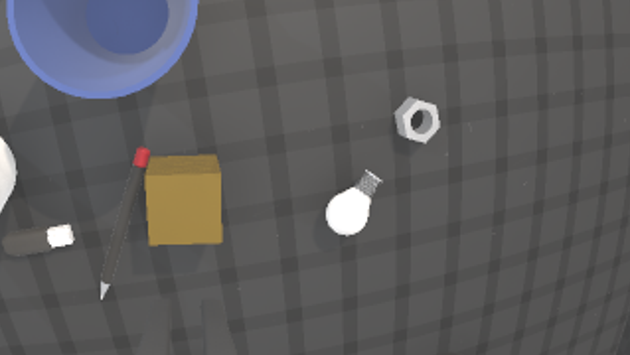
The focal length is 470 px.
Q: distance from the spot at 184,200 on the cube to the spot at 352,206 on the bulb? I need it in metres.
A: 0.106 meters
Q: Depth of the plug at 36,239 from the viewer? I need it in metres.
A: 0.263 meters
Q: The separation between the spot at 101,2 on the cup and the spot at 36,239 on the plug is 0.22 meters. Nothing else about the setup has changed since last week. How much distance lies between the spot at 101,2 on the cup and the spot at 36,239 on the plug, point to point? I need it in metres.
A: 0.22 meters
